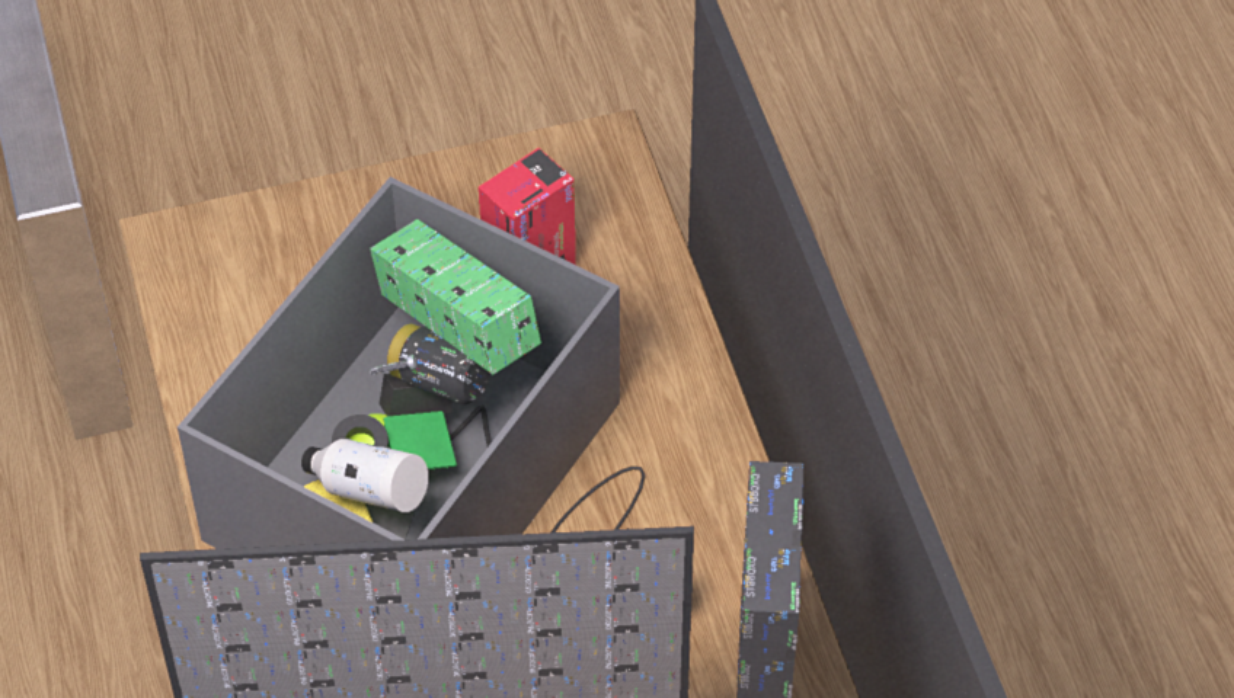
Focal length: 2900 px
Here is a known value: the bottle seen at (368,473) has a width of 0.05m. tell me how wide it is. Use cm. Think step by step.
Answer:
Physical span = 5.0 cm (your figure)
So the width is 5.0 cm.
